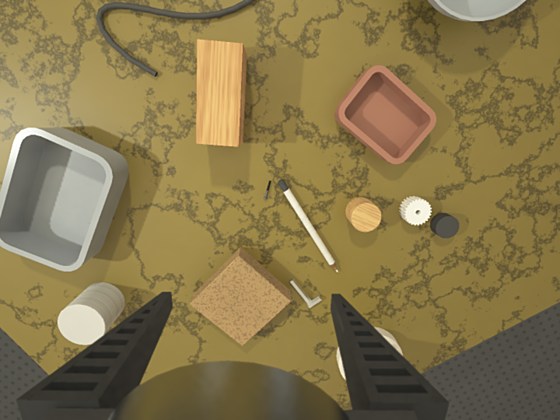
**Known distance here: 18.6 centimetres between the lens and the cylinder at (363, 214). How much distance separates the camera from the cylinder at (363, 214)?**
18.6 centimetres.

